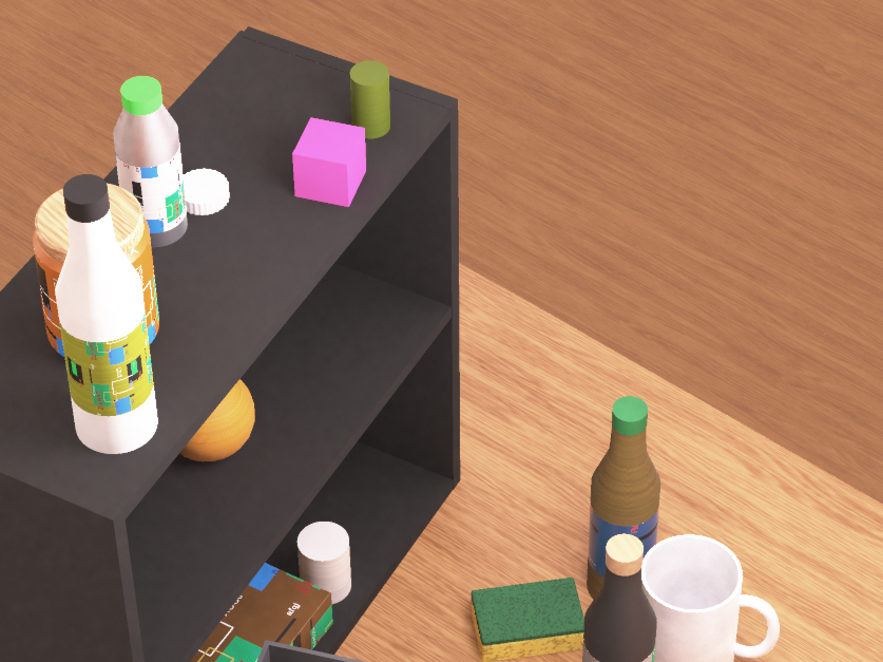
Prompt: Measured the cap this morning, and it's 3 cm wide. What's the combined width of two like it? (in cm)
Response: 6 cm

